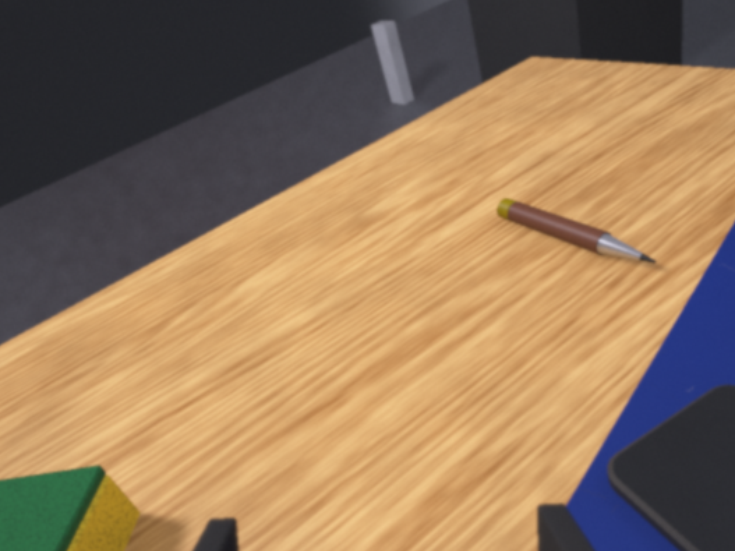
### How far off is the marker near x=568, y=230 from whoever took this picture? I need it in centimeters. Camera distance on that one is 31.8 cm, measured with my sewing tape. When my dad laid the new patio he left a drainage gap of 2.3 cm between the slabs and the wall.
From what you told me, 31.8 cm.

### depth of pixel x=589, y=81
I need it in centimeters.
That's 50.9 cm.

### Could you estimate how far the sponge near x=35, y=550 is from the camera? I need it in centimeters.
Depth: 21.1 cm.

